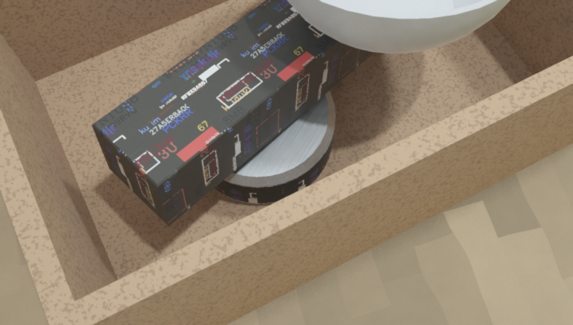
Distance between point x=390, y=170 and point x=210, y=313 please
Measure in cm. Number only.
11.4
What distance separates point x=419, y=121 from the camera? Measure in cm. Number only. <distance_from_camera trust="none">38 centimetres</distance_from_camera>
37.8
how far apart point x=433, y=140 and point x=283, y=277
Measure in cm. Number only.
10.4
